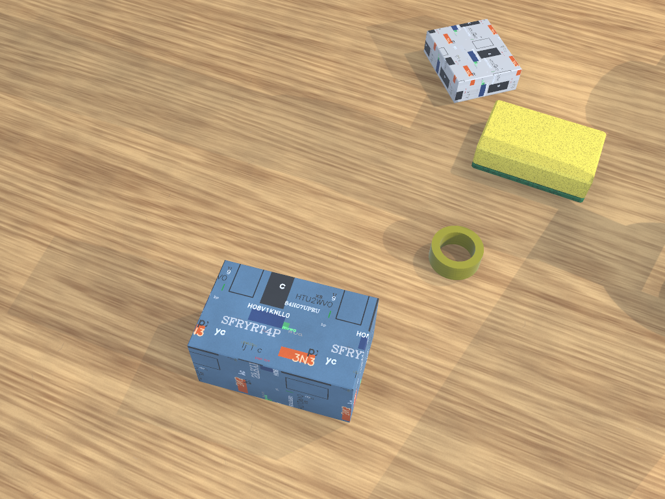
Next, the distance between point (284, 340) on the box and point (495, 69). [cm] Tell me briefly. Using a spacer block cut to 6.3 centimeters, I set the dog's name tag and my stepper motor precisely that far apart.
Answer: About 40.2 centimeters, straight-line.
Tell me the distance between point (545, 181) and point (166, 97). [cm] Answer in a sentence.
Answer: The distance is about 40.5 centimeters.
